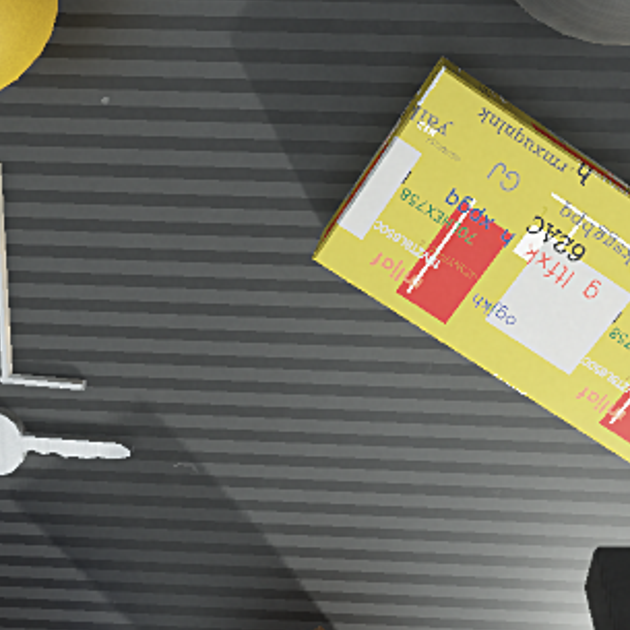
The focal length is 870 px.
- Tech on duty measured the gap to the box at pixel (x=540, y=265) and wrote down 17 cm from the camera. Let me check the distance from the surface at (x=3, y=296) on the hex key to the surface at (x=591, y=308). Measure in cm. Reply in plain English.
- Straight line: 13 cm.
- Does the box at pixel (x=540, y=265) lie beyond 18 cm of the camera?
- No.
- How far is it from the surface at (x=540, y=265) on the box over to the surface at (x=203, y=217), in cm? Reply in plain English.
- 8 cm
